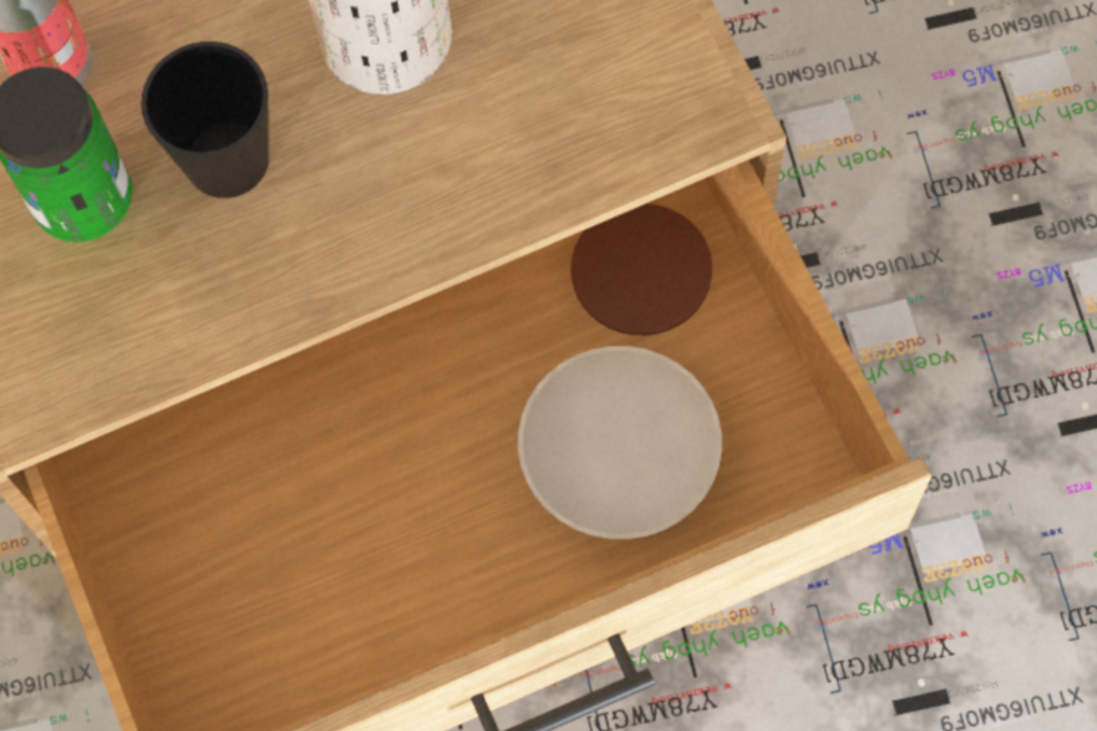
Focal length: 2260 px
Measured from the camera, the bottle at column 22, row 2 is 1.3 meters away.
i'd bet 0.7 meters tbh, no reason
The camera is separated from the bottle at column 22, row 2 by 1.3 meters.
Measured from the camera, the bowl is 1.4 meters away.
